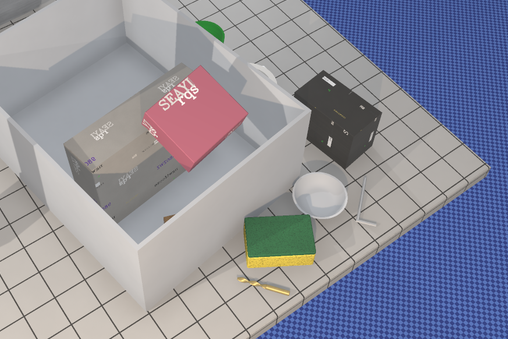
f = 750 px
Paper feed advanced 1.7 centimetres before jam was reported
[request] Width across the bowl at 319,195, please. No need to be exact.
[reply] 8 centimetres
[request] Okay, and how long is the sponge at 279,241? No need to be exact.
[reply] 9 centimetres
